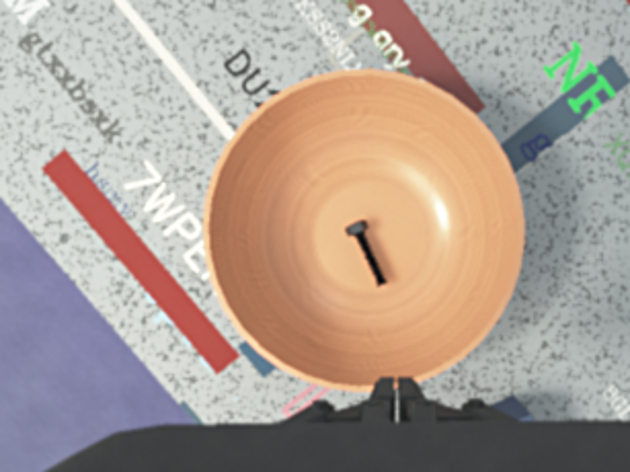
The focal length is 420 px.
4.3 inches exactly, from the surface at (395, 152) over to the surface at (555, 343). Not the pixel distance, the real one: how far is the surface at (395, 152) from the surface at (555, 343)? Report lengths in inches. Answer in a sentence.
I get 4.3 inches.
